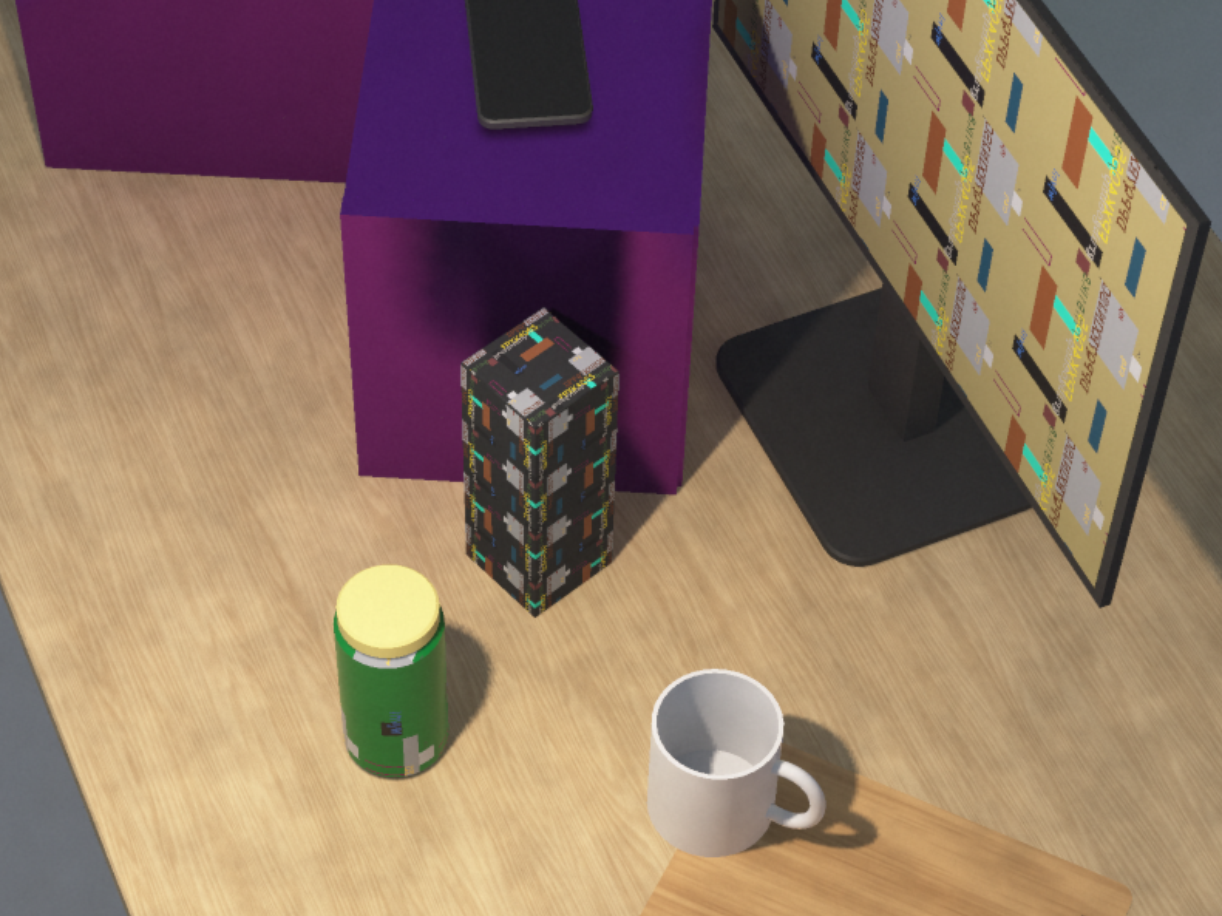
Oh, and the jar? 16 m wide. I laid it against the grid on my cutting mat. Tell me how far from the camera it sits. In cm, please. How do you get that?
16 m can't be right, so I'll go by the picture.
True span ≈ 6.7 cm
Opposite edges: (339, 672), (445, 668)
Apparent span = √((445 - 339)² + (672 - 668)²) = 106 px
Focal length ≈ 3030 px
Distance from the camera = focal length · true span / apparent span = 3030 · 6.7 / 106 = 191.5 cm
